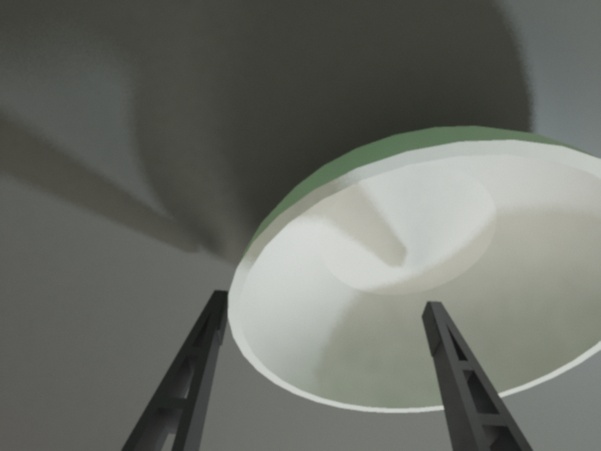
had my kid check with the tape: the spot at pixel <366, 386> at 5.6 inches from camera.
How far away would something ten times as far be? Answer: 56 inches
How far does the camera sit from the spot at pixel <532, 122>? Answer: 4.2 inches
